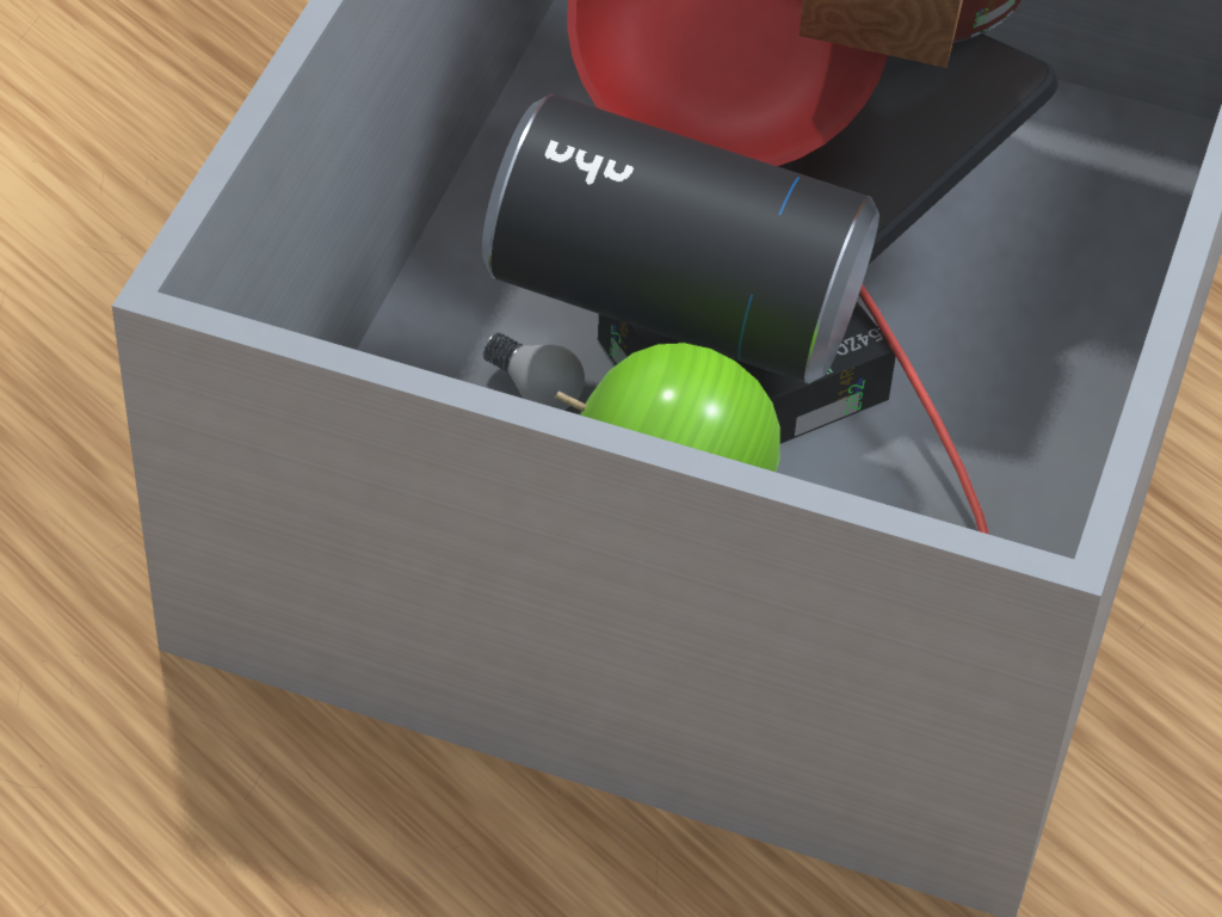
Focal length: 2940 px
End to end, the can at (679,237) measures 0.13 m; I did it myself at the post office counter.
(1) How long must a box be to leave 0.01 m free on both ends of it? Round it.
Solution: 0.15 m.
